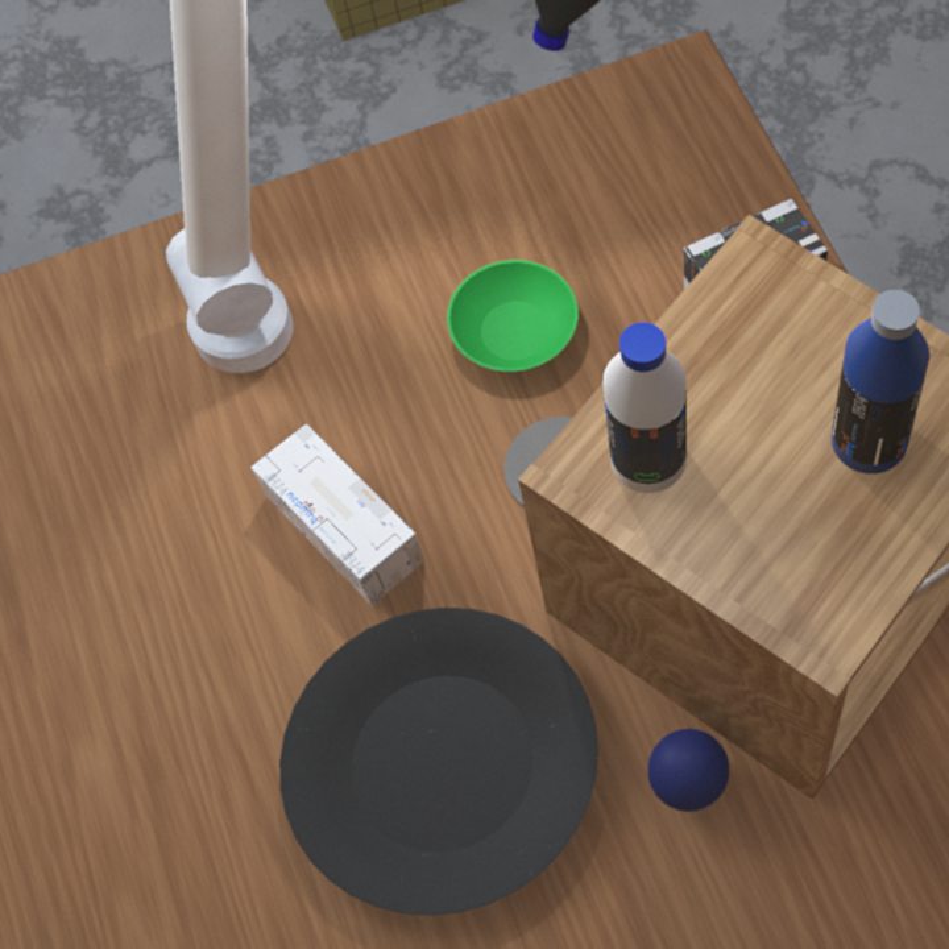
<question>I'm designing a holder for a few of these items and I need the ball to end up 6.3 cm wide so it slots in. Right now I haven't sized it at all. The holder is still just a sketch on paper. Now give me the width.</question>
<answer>6.5 cm</answer>
